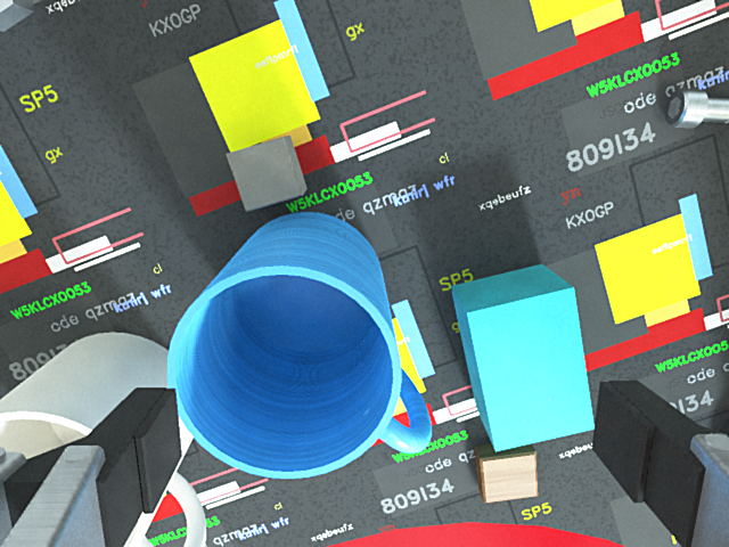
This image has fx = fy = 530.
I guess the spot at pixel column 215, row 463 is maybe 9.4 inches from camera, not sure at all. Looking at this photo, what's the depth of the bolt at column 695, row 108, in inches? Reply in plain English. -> The depth is 10.1 inches.
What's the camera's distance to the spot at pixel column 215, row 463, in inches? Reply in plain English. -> The spot at pixel column 215, row 463 sits about 12.7 inches away.
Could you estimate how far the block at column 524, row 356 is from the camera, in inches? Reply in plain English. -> It's 10.3 inches away.
